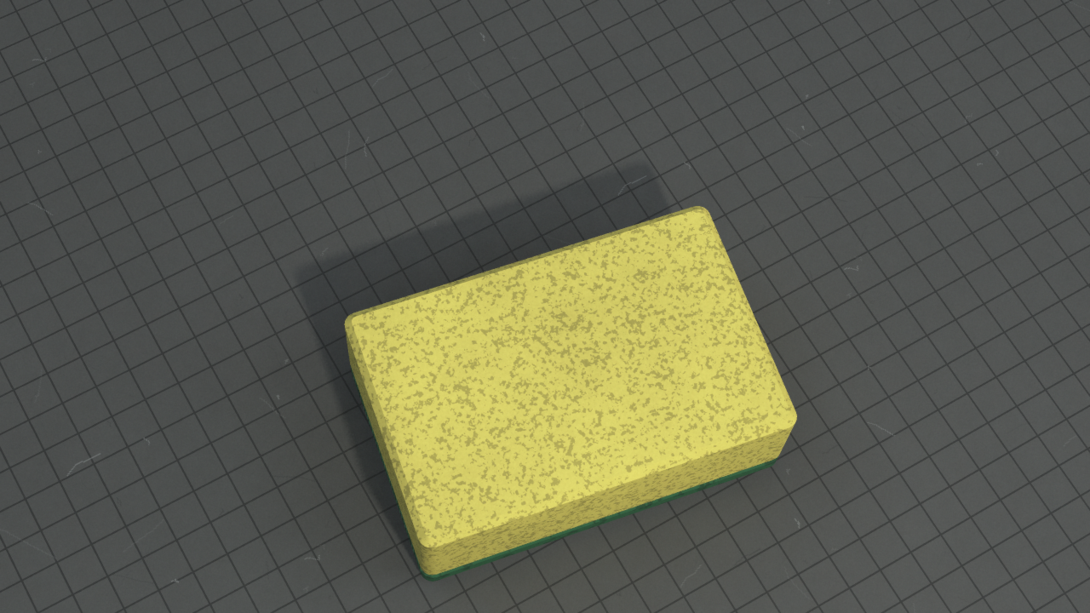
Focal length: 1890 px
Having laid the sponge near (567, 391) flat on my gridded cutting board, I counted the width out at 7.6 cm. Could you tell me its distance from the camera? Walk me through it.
True span ≈ 7.6 cm (from the question)
Edges: (528, 259), (617, 519)
Span in the image = √((617 - 528)² + (519 - 259)²) = 275 px
Depth = focal length × true span / span in the image = 1890 × 7.6 / 275 = 52.2 cm
